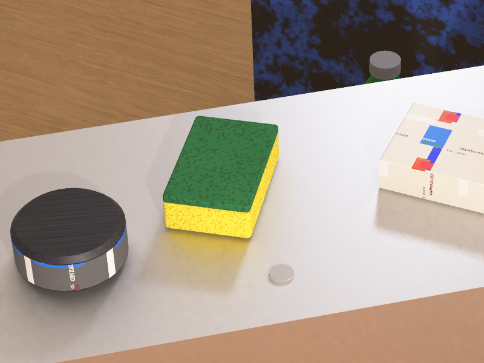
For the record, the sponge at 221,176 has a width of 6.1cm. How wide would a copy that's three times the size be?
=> That would be 18.3cm.
